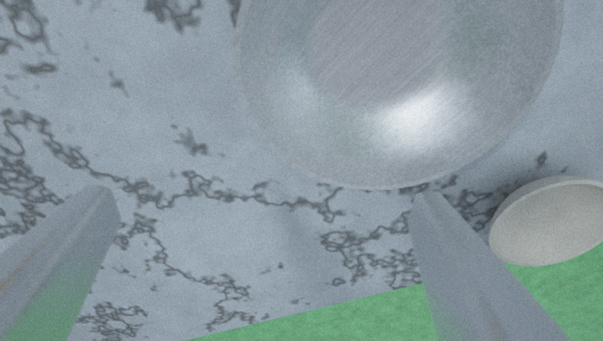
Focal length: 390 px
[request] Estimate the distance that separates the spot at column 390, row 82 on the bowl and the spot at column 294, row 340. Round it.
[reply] About 2.22 m.
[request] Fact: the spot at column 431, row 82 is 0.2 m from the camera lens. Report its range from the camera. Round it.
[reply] 0.2 m.
